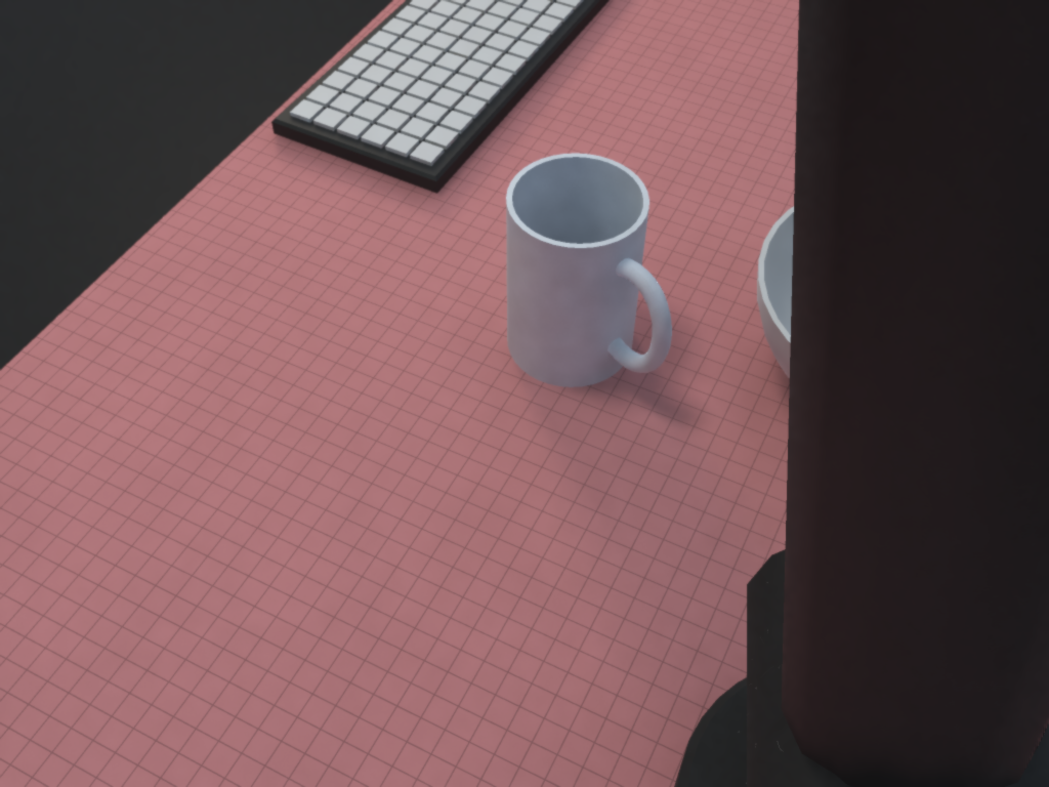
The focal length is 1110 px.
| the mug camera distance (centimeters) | 55.6 |
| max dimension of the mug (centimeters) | 12.5 |
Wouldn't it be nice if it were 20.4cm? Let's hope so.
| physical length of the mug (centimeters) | 12.5 |
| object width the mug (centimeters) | 7.5 |
